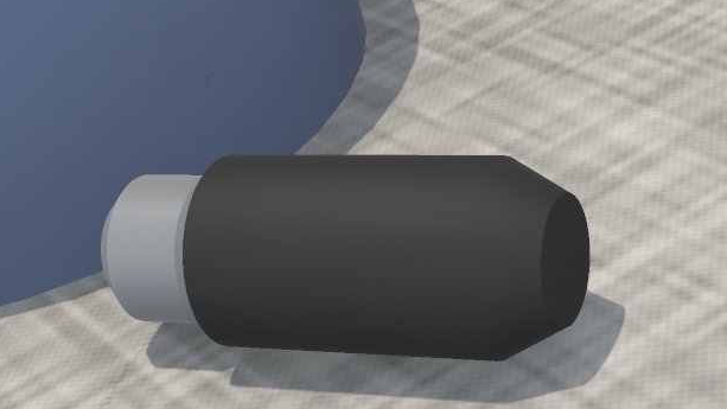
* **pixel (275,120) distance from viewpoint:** 0.26 m
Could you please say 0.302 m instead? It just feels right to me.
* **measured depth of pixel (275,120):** 0.26 m
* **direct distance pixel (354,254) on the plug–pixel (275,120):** 0.058 m
